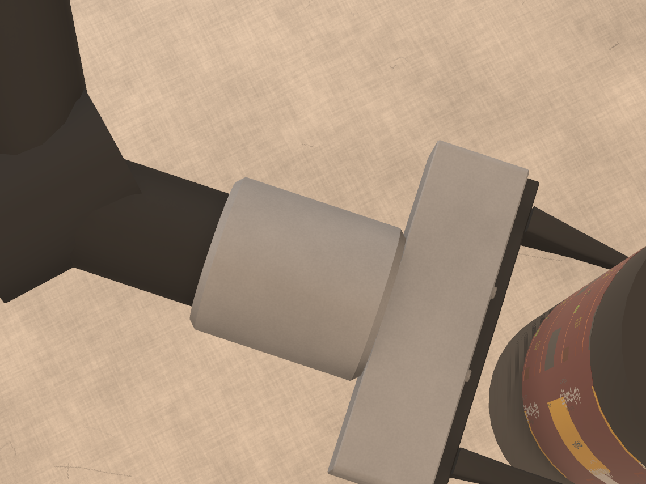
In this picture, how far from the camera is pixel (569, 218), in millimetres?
932 mm.

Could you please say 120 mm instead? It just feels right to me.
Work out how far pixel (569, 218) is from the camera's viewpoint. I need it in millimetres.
932 mm.

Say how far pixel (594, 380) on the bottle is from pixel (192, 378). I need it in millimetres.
442 mm.

